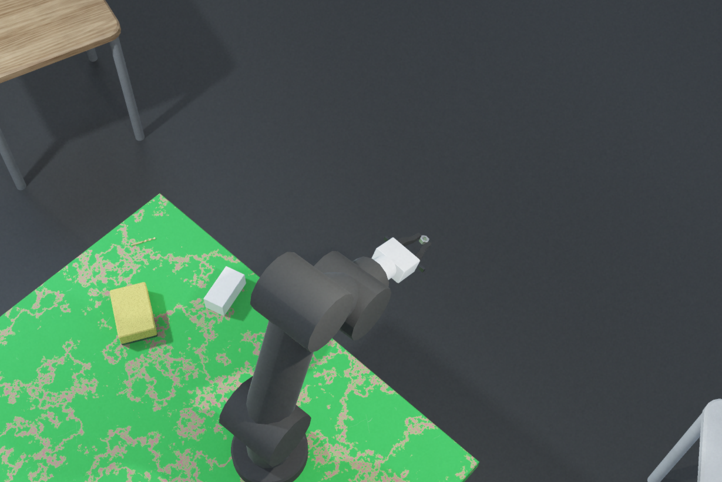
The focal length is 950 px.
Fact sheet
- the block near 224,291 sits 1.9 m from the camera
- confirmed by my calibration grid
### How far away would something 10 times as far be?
That comes to 19 m.

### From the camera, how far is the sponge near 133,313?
Depth: 1.87 m.

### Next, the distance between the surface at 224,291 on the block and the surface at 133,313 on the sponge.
Straight line: 0.18 m.

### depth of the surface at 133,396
It's 1.81 m away.

